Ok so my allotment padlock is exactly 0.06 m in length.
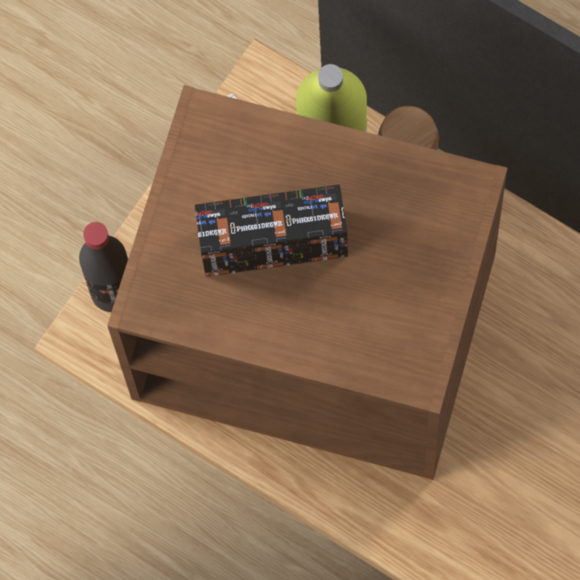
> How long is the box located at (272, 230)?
0.17 m
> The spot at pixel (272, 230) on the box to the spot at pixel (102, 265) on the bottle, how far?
0.34 m
